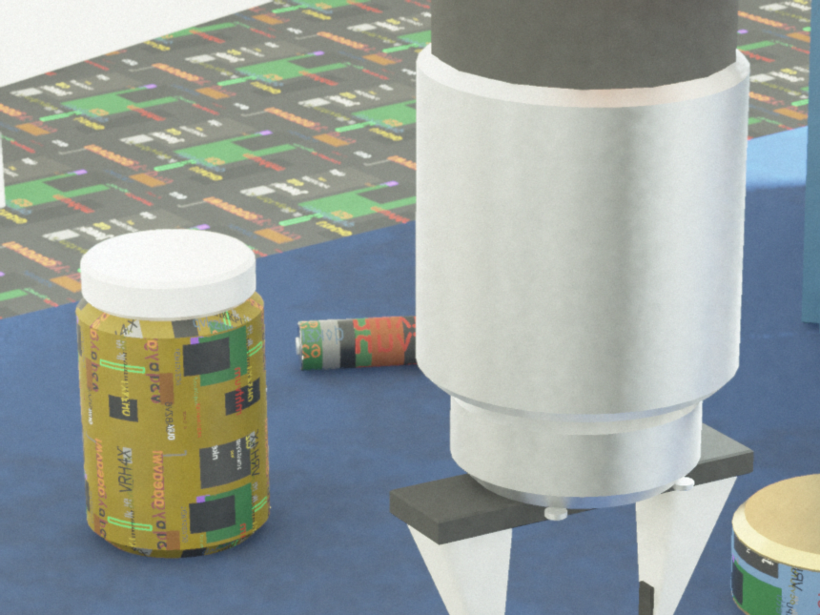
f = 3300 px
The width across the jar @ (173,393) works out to 2.7 in.
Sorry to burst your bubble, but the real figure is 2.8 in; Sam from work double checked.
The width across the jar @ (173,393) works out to 2.8 in.
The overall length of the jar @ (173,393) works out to 5.1 in.
